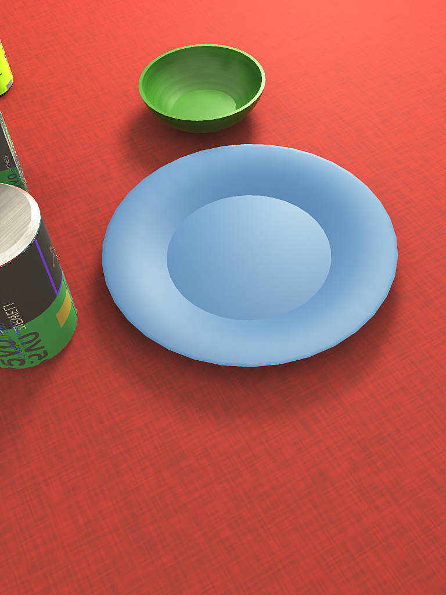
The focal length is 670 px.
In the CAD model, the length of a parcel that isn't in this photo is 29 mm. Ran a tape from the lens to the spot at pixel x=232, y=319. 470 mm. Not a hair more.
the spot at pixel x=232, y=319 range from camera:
470 mm
